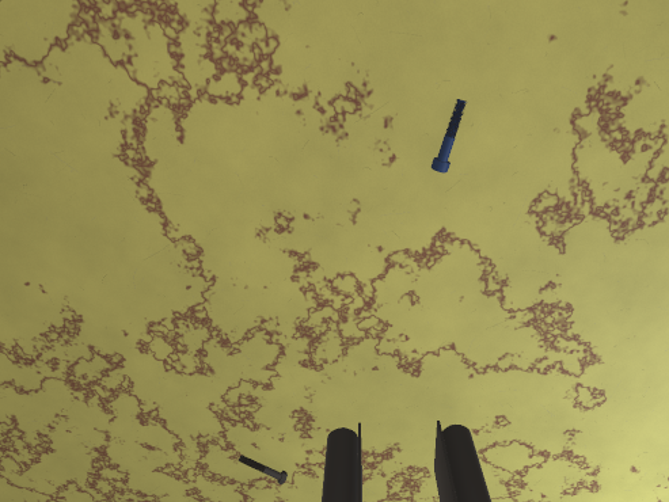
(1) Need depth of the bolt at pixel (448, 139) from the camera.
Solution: 8 inches
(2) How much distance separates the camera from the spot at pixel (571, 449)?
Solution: 11.7 inches
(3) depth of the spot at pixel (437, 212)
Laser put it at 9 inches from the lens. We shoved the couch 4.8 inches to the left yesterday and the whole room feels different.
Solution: 9 inches
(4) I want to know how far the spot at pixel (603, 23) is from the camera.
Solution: 7 inches
